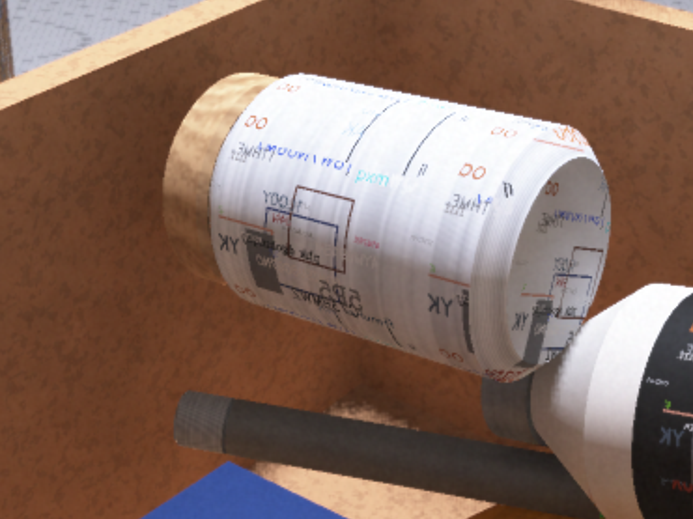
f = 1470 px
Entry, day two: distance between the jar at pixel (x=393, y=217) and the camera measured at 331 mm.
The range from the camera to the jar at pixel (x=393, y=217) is 331 mm.
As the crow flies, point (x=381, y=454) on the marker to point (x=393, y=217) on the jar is 80 mm.
